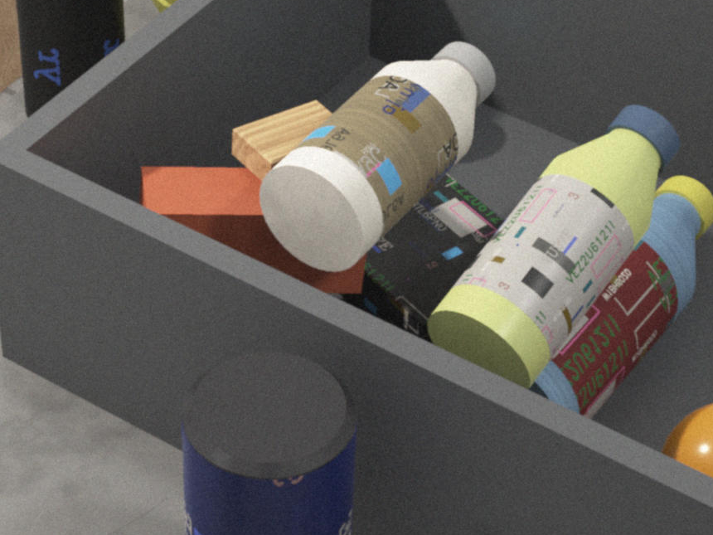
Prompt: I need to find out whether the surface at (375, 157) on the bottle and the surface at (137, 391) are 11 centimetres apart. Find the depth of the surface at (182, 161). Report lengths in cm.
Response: 108.3 centimetres.

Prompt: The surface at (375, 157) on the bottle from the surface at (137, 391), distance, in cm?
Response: 15 centimetres.

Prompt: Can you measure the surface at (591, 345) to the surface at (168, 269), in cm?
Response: 18.5 centimetres.

